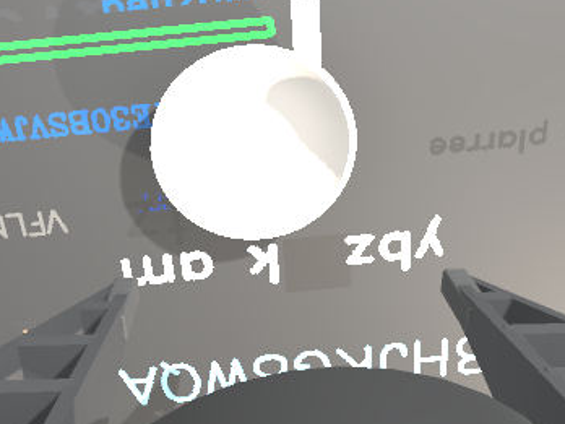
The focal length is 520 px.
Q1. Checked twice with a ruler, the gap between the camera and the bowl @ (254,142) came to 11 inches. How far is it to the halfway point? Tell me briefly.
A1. That would be 5.5 inches.

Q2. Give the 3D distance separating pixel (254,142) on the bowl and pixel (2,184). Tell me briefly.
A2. 5.6 inches

